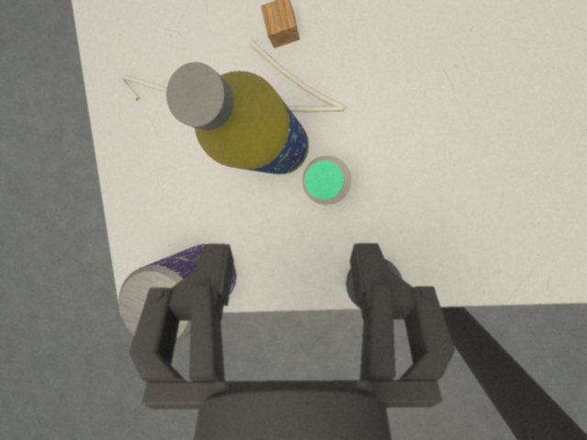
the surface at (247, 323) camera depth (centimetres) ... 121
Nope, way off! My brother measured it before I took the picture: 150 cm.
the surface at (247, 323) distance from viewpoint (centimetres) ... 150
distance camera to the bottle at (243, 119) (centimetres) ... 22
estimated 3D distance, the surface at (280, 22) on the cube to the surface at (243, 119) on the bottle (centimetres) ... 23
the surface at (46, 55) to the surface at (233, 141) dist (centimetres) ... 190
